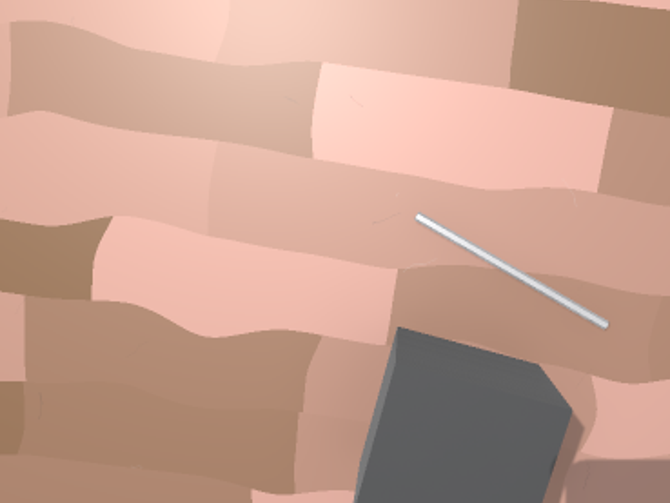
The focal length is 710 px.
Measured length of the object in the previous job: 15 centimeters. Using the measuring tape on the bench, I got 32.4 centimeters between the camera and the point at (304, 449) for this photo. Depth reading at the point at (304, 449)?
32.4 centimeters.
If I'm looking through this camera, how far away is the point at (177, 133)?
31.6 centimeters.
